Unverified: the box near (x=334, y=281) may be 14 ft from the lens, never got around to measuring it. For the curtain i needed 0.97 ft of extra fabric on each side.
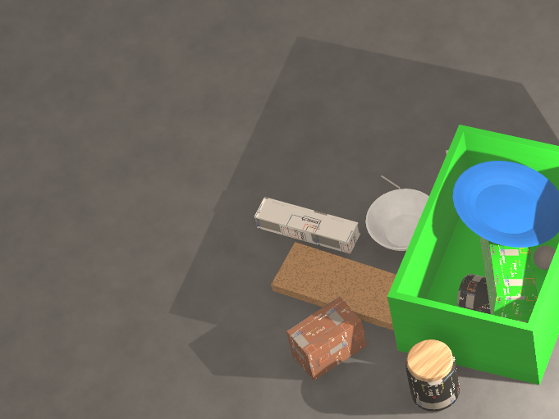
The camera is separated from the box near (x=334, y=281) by 16.6 ft.
